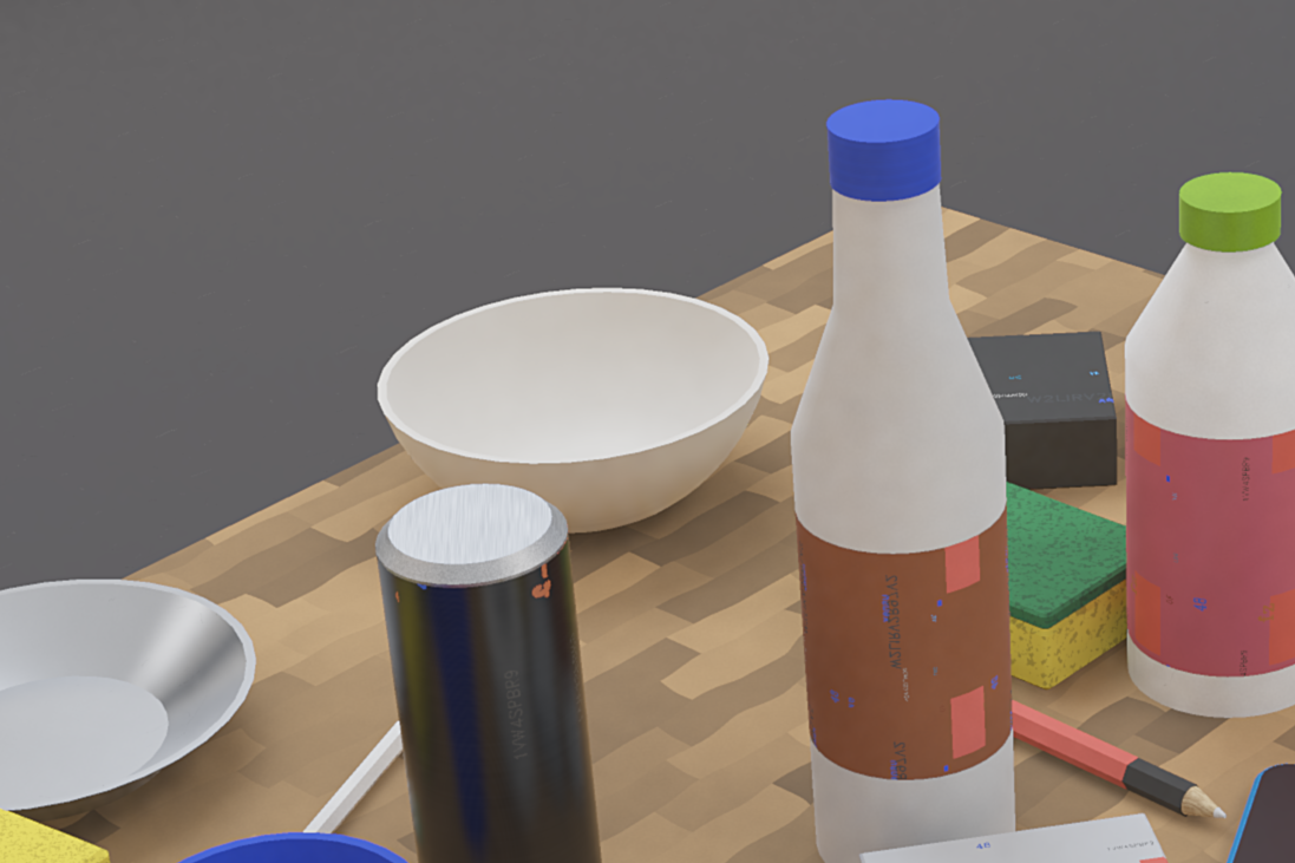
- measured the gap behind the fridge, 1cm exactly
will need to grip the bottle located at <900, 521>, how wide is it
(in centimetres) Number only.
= 5.9
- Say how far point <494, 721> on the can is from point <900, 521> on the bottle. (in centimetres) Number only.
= 12.4
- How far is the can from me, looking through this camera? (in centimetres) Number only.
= 88.1
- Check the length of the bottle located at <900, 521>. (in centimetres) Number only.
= 21.9
